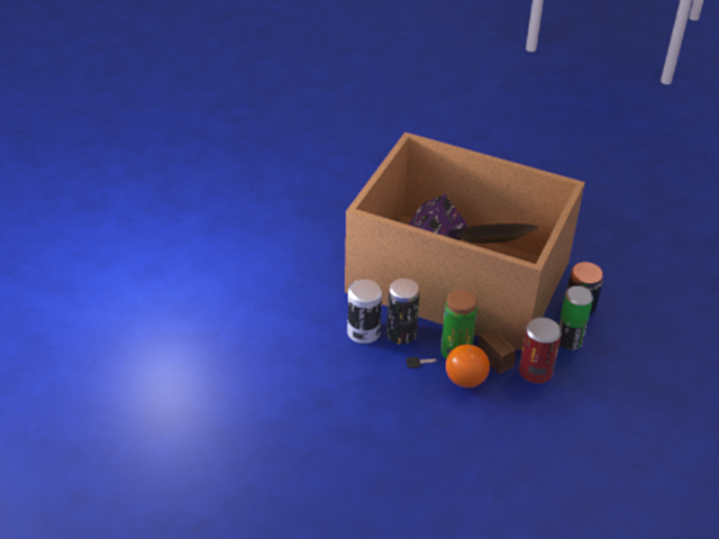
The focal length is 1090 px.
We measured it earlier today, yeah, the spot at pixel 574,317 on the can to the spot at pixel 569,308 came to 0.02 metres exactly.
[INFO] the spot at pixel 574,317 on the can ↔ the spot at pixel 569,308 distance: 0.02 metres
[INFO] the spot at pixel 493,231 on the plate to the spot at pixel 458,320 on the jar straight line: 0.28 metres
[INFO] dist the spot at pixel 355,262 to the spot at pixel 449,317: 0.23 metres
